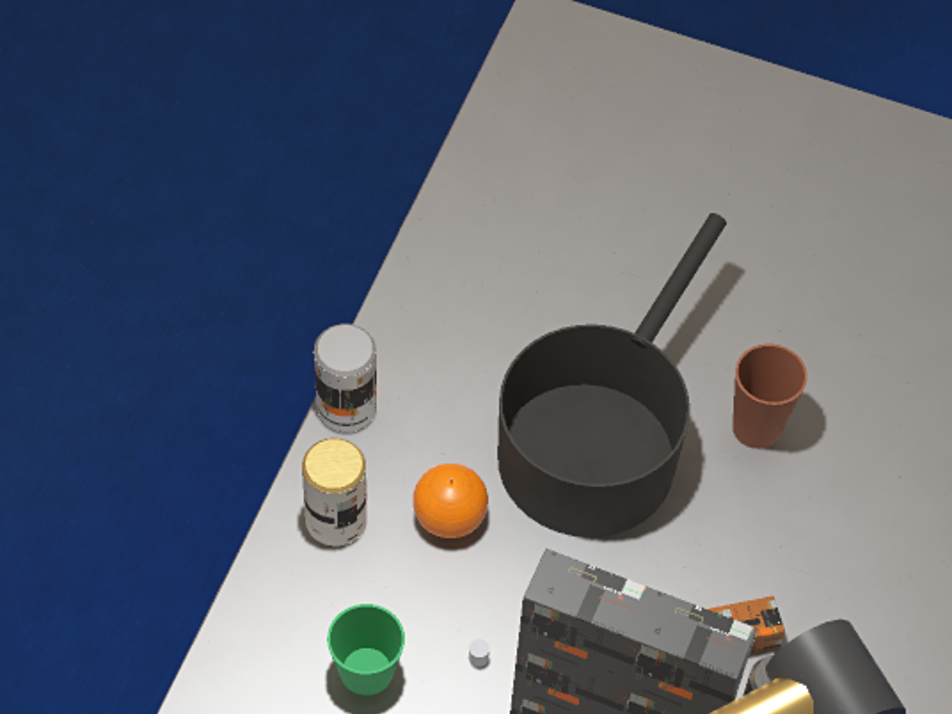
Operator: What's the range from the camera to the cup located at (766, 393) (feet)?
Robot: About 8.3ft.
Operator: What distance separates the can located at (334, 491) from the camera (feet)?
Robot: About 7.7ft.
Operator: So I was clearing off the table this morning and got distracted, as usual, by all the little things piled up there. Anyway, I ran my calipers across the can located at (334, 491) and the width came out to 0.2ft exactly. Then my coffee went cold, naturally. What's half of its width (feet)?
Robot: 0.1ft.
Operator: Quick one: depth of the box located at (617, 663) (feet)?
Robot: About 6.8ft.
